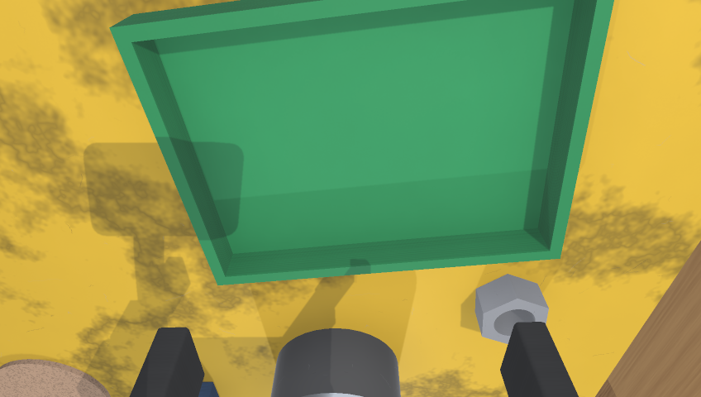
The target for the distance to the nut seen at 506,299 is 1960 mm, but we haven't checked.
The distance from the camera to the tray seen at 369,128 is 214 mm.
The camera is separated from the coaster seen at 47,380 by 341 mm.
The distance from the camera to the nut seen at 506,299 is 261 mm.
